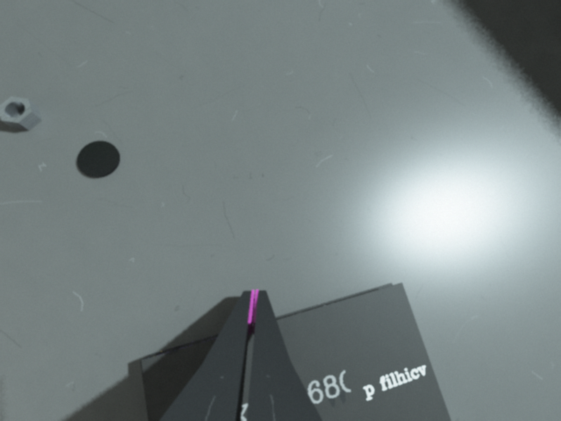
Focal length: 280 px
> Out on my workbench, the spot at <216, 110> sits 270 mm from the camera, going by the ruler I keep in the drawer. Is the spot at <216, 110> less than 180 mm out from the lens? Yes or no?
no
